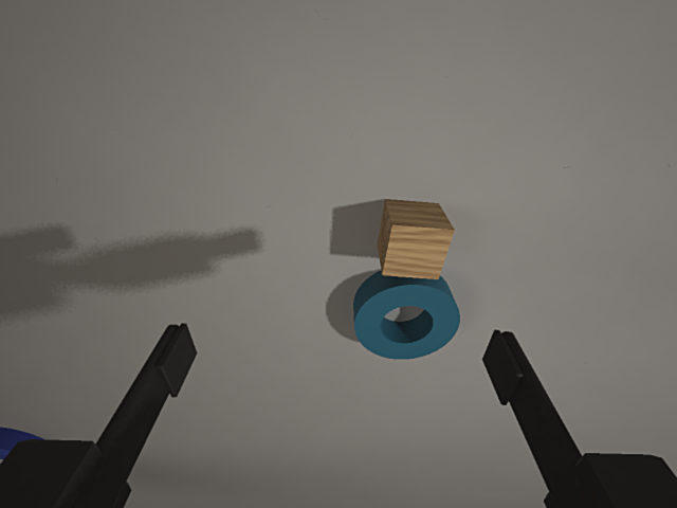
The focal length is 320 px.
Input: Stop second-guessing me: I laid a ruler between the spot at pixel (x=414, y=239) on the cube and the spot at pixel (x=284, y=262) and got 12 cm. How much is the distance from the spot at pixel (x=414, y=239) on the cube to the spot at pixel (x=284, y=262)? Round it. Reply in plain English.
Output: Using the given value, 12 cm.
